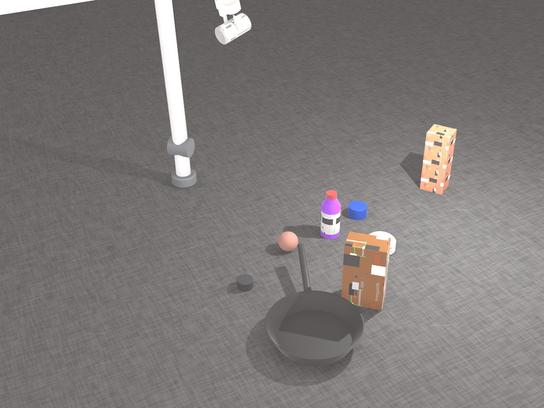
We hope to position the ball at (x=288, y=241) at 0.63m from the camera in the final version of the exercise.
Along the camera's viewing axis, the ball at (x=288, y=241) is 1.97m out.
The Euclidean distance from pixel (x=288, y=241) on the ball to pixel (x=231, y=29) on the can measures 0.89m.
